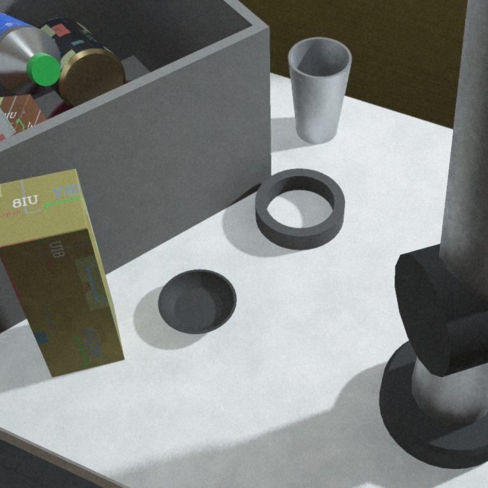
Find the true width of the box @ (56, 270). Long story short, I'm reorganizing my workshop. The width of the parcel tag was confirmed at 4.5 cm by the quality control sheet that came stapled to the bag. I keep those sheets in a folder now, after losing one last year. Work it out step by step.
Distance from the camera ≈ 69.9 cm
Endpoints: (12, 285), (101, 260)
Span in the image = sqrt((101 - 12)^2 + (285 - 260)^2) = 92 px
Focal length ≈ 840 px
True span = distance from the camera * span in the image / focal length = 69.9 * 92 / 840 = 7.7 cm
